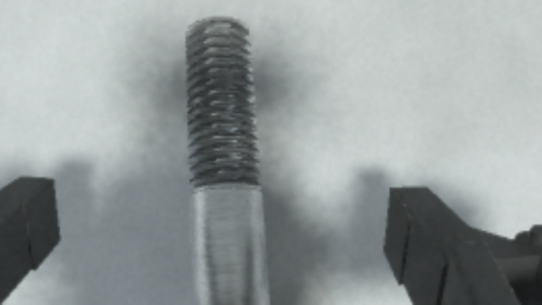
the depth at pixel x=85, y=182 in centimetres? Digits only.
15.7
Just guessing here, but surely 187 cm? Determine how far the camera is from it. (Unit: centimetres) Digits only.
15.7
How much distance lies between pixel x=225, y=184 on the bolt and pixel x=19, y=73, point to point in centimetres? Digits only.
9.6
